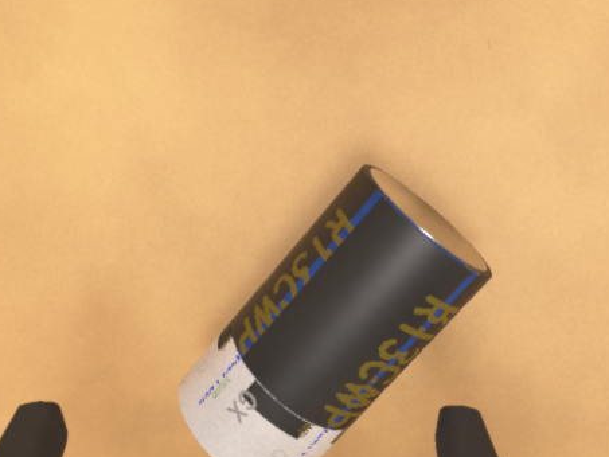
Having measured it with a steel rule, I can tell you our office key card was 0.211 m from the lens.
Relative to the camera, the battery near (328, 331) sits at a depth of 0.137 m.
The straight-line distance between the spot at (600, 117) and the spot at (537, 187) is 0.019 m.
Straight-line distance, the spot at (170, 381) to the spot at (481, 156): 0.09 m.
